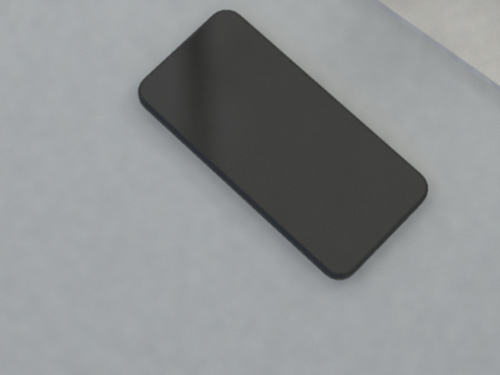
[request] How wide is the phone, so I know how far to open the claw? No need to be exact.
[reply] 7 centimeters
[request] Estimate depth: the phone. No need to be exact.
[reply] 65 centimeters
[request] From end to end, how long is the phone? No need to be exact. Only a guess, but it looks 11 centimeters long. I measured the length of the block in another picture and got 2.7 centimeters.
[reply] 15 centimeters
